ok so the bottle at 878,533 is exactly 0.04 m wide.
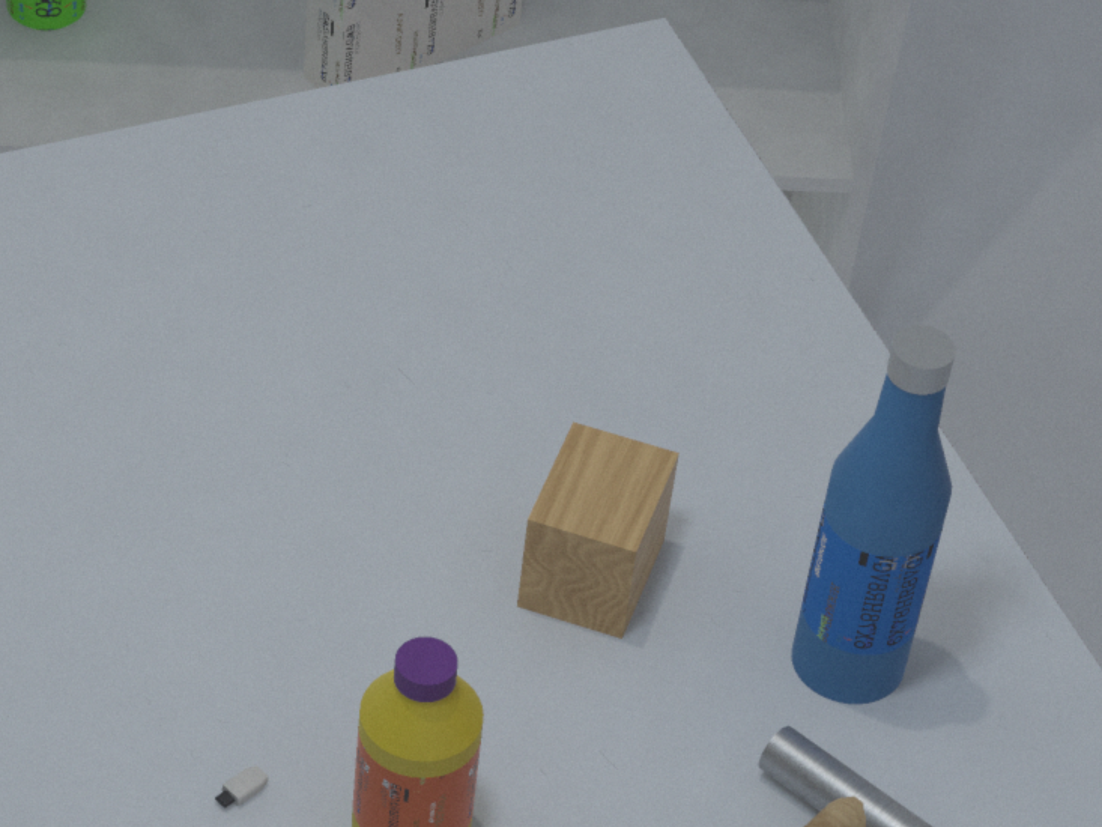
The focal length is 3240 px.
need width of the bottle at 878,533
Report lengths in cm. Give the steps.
Real span = 4.0 cm (given)
No estimate is needed, so the answer is 4.0 cm.
